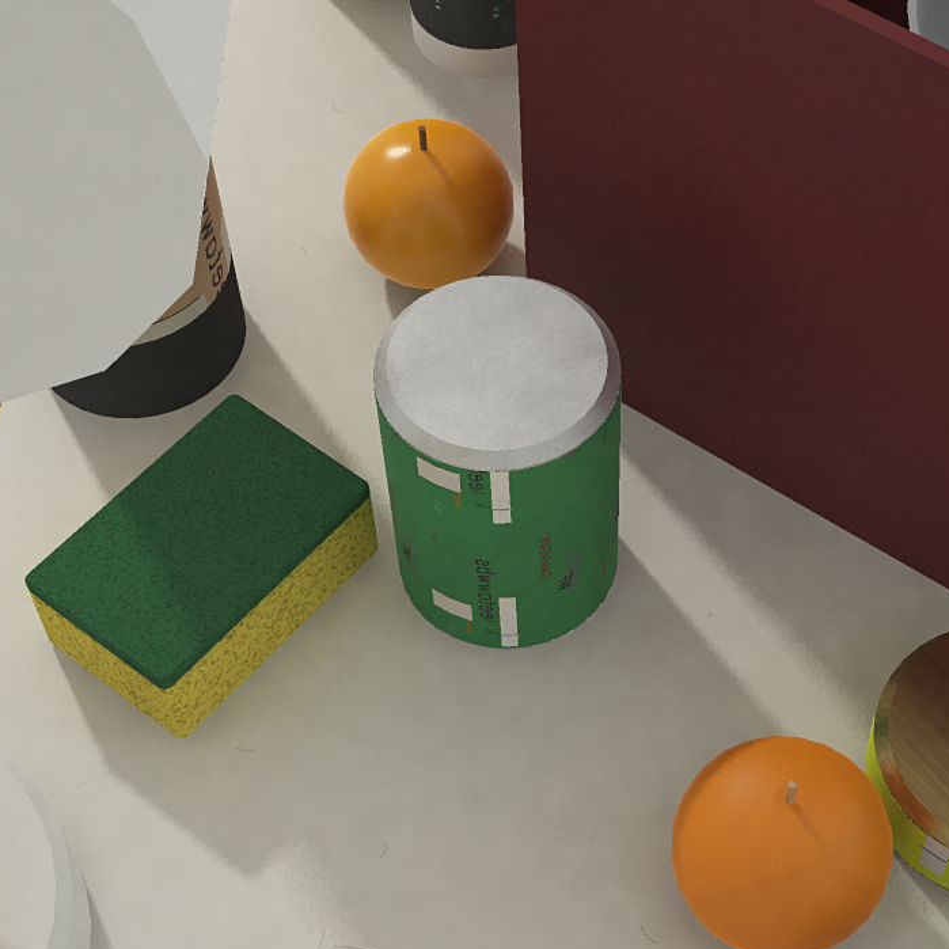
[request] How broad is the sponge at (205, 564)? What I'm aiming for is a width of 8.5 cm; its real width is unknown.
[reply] 7.1 cm
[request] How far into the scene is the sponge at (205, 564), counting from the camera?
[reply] 66.8 cm
